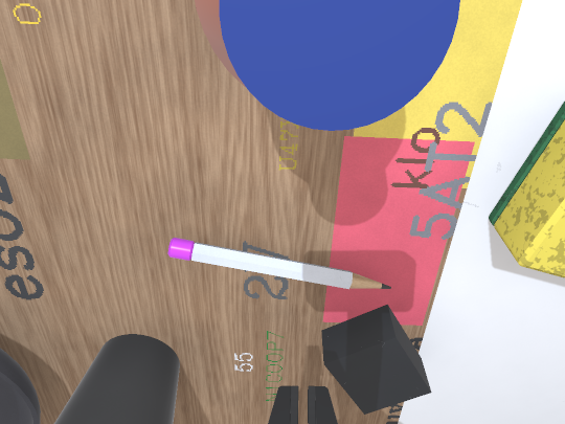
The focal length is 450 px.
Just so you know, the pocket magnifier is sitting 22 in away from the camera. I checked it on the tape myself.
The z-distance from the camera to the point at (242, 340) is 10.1 in.
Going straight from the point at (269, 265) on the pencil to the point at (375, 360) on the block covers 2.9 in.
